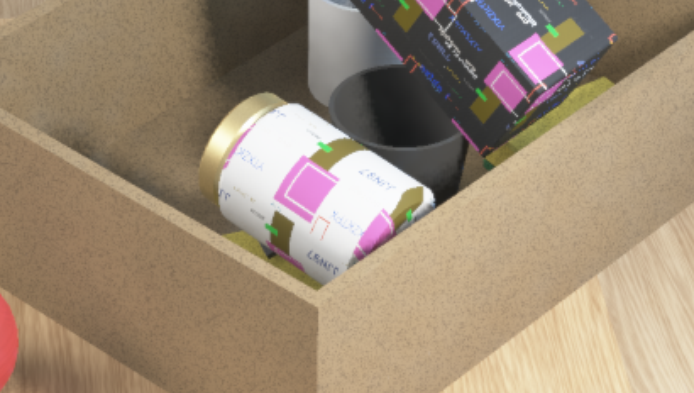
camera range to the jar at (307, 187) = 1.54m
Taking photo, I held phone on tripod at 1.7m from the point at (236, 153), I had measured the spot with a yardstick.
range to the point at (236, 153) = 1.7m
